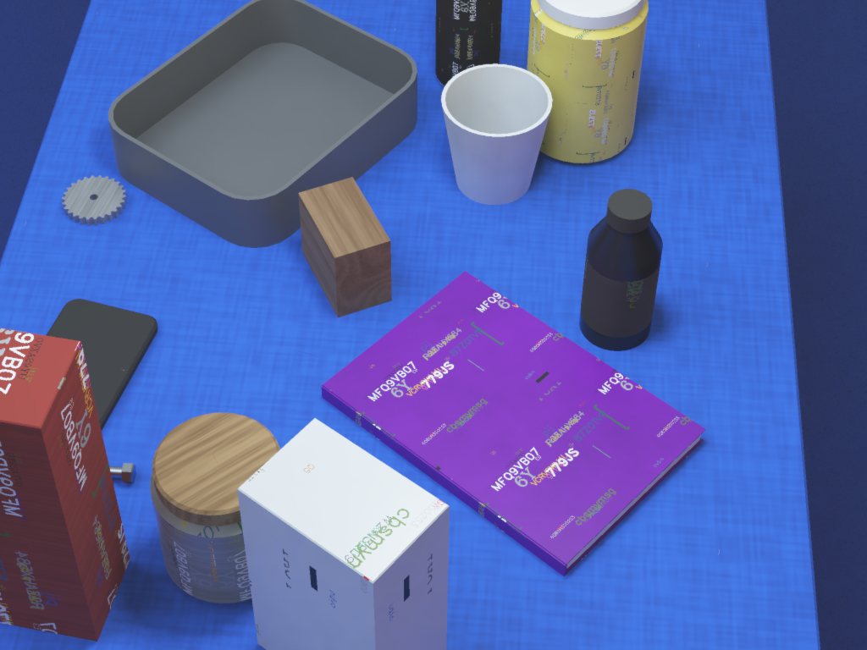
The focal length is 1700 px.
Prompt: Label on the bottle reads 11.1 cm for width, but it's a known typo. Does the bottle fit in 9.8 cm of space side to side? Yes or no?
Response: yes

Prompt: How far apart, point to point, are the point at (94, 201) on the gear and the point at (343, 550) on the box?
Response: 50.1 cm

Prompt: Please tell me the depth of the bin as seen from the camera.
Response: 137.8 cm

